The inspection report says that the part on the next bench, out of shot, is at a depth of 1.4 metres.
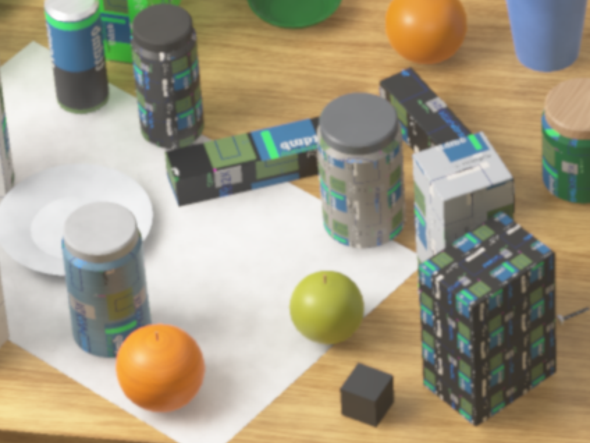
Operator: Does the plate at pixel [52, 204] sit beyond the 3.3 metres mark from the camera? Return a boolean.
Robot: true
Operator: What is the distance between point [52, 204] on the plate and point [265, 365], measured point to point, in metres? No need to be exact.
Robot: ~0.3 metres
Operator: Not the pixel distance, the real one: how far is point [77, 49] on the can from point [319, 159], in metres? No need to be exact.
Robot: ~0.3 metres
